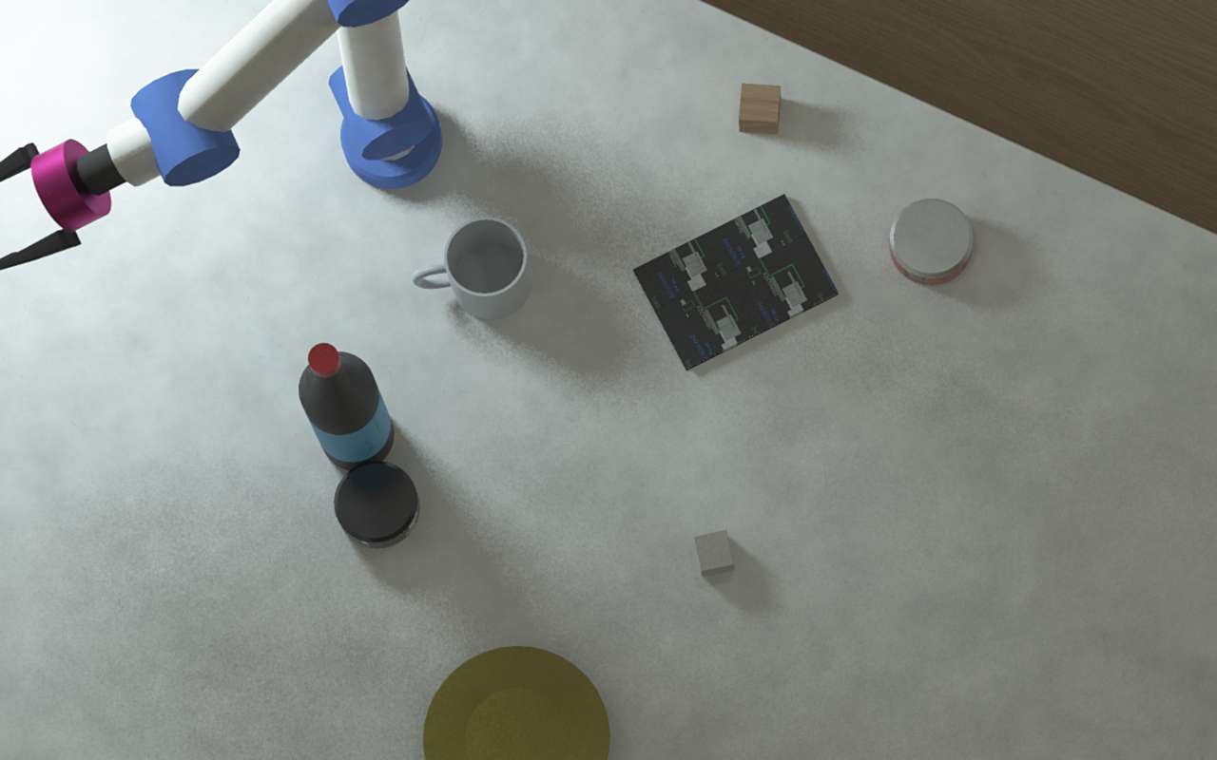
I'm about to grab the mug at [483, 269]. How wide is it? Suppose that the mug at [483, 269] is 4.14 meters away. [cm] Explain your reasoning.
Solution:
Distance from the camera = 414.0 cm (from the question)
Edges: (446, 246), (530, 290)
Size in pixels = √((530 - 446)² + (290 - 246)²) = 95 px
Focal length ≈ 4340 px
Actual size = distance from the camera · size in pixels / focal length = 414.0 · 95 / 4340 = 9.1 cm
